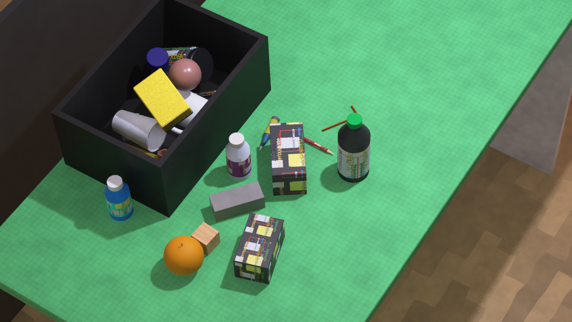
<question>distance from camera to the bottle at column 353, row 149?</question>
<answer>2.53 metres</answer>
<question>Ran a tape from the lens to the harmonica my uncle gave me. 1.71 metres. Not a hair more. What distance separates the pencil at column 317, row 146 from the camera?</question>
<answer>2.66 metres</answer>
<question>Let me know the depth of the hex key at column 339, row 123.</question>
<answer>2.7 metres</answer>
